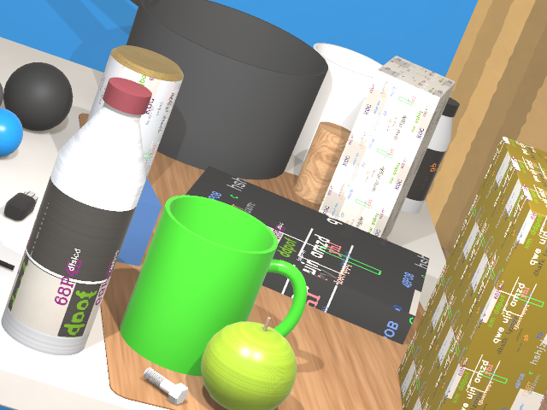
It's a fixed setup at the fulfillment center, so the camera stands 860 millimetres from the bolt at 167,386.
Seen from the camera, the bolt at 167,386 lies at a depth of 860 millimetres.
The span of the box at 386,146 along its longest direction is 134 millimetres.
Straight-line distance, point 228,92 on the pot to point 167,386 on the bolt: 389 millimetres.
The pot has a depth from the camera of 1200 millimetres.
